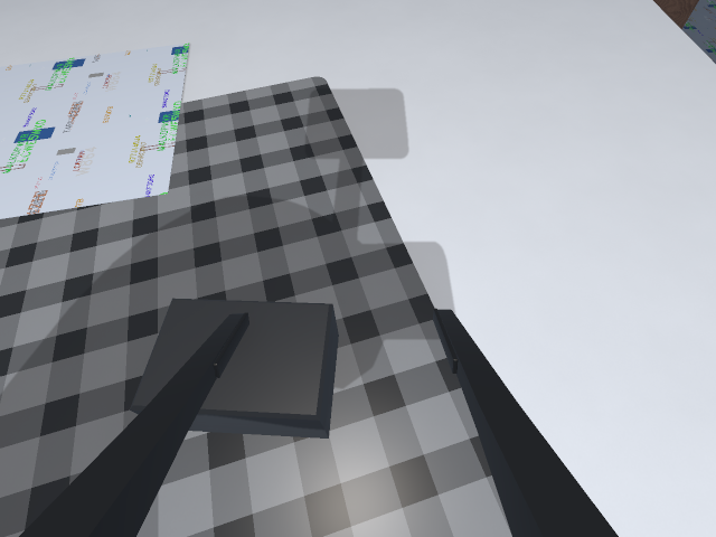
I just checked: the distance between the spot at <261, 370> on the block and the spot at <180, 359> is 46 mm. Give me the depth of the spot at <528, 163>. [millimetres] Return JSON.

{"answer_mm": 363}

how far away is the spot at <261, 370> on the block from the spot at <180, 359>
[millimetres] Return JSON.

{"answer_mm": 46}

